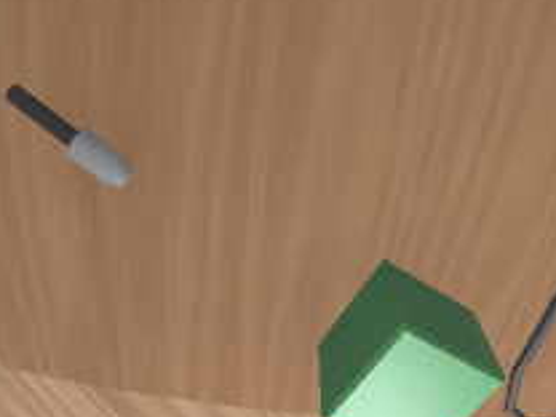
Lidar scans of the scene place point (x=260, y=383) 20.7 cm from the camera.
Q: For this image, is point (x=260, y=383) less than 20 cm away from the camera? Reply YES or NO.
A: NO
